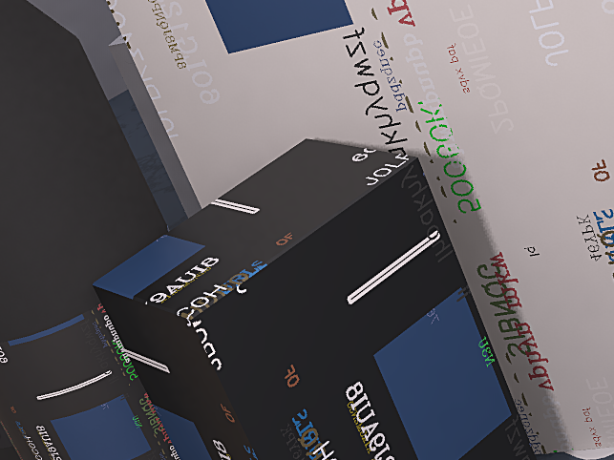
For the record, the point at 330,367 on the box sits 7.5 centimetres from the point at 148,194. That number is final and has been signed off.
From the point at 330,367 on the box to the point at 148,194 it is 7.5 centimetres.
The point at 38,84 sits 40.9 centimetres from the camera.
